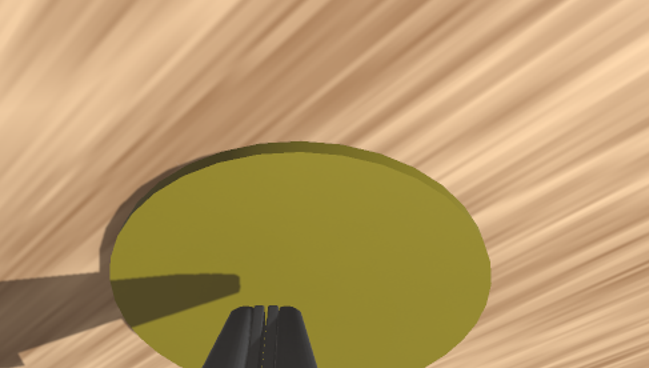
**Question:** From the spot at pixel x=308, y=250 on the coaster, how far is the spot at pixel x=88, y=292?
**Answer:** Roughly 65 millimetres in a straight line.

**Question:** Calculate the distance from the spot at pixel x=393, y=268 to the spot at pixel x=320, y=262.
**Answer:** The distance is about 19 millimetres.

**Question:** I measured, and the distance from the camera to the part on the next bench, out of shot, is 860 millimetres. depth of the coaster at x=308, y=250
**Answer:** Estimated at 117 millimetres.

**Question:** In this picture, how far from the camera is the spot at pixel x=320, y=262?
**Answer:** Approximately 120 millimetres.

